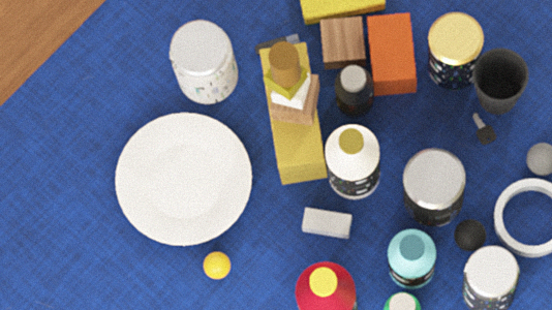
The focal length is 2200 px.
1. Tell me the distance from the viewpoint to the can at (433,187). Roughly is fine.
2.6 m
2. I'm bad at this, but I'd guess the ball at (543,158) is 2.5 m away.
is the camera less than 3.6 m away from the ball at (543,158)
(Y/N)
Y
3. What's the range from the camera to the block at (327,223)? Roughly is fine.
2.7 m
